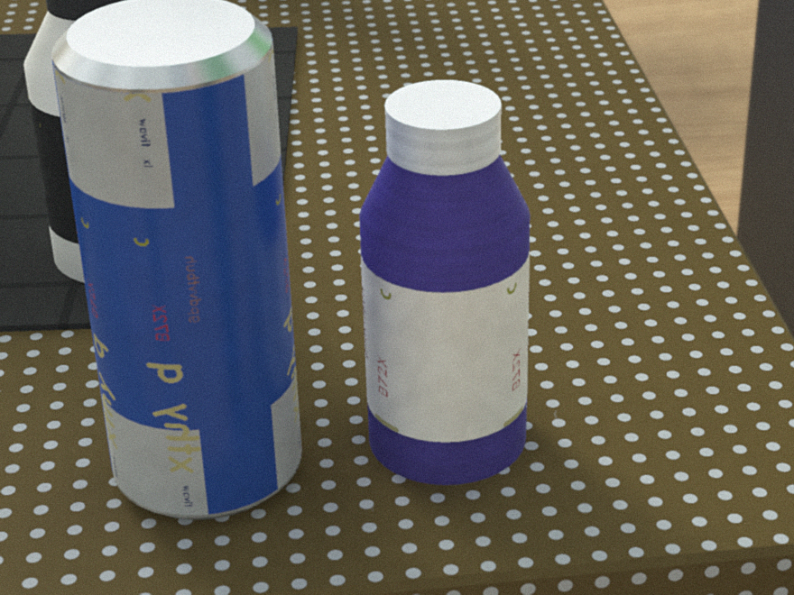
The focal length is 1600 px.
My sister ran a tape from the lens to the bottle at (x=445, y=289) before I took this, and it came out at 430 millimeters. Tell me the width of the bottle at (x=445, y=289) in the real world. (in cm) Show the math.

Depth = 43.0 cm (from the question)
Edges: (362, 282), (528, 282)
Size in pixels = 528 - 362 = 166 px
True size = depth × size in pixels / focal length = 43.0 × 166 / 1600 = 4.5 cm
